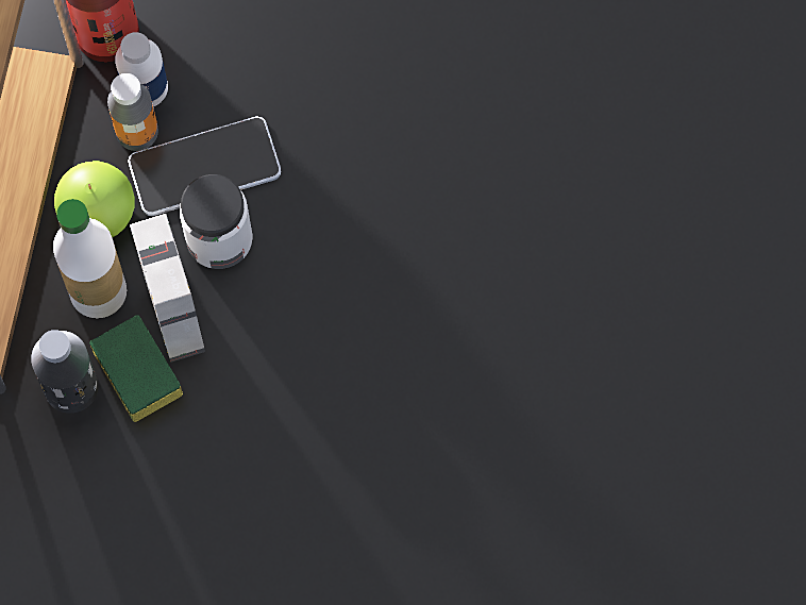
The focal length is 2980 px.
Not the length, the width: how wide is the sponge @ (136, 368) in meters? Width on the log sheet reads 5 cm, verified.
0.05 m.
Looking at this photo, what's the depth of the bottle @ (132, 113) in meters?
2.57 m.
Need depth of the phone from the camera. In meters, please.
2.63 m.
